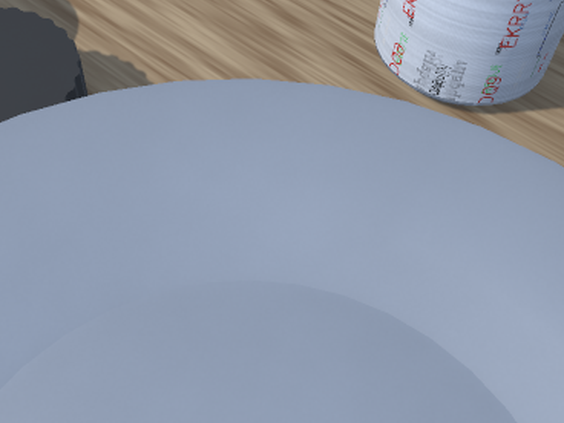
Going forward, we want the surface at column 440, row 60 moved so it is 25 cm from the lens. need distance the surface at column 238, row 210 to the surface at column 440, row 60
7.3 cm.
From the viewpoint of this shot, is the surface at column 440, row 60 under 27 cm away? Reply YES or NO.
YES.
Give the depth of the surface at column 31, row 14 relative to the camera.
19.9 cm.
